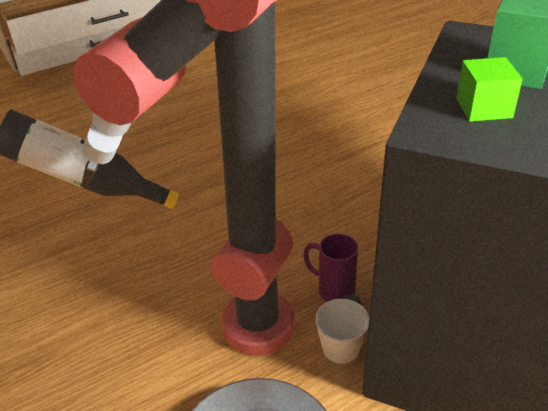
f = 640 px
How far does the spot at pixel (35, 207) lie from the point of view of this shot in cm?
140.9 centimeters

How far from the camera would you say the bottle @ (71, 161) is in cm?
101.9 centimeters

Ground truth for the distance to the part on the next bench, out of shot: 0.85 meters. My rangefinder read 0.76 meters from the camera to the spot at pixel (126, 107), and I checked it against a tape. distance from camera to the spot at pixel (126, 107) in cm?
76 centimeters

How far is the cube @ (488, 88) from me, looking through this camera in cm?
70.7 centimeters

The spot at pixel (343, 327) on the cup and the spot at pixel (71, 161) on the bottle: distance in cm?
53.4 centimeters

